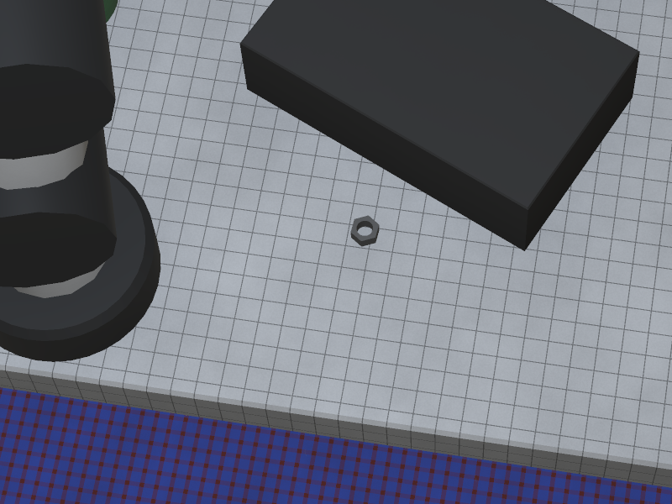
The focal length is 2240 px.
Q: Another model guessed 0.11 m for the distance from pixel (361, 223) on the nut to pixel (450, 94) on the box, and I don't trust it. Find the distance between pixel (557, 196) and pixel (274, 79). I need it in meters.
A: 0.155 m
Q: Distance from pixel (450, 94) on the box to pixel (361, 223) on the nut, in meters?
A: 0.08 m
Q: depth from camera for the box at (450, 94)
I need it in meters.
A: 1.103 m
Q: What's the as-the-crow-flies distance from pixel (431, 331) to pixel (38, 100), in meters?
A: 0.292 m
